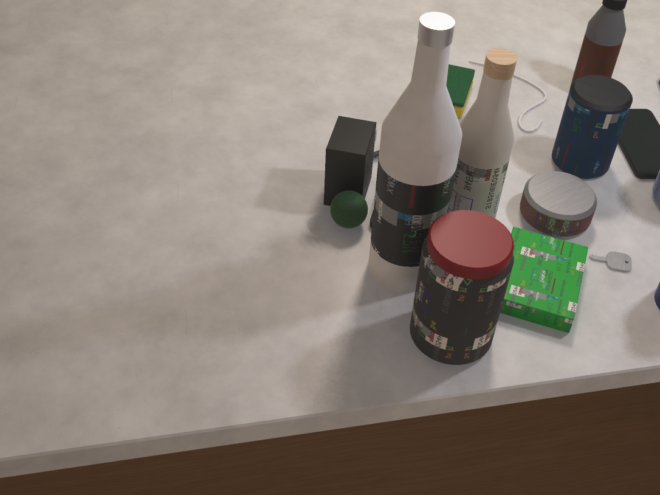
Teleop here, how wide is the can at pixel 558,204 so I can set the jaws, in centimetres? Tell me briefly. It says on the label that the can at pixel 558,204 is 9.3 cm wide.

9.3 cm

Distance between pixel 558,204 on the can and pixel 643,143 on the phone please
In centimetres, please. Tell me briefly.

24.3 cm

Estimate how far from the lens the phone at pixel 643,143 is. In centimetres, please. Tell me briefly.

It's 119.8 cm away.

